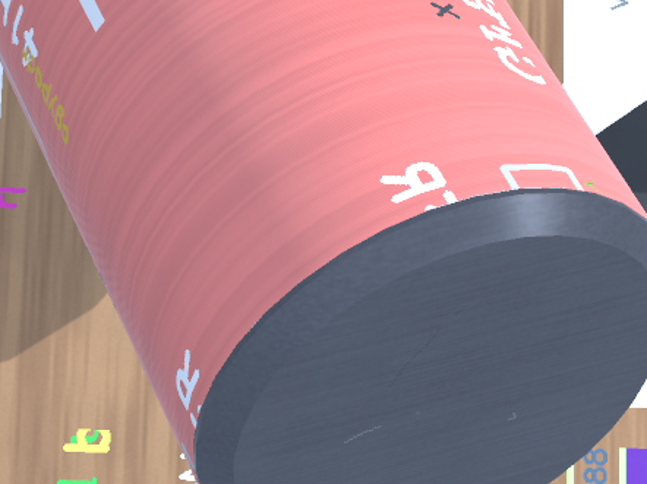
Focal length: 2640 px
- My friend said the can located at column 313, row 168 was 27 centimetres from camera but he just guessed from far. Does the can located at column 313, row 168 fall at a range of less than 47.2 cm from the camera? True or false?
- True
